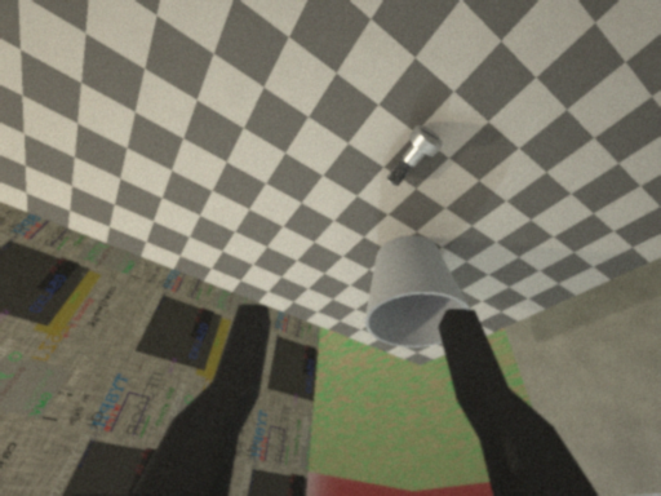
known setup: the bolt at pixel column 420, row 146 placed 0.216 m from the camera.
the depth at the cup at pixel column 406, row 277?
0.26 m
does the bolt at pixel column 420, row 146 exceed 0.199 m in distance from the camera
yes
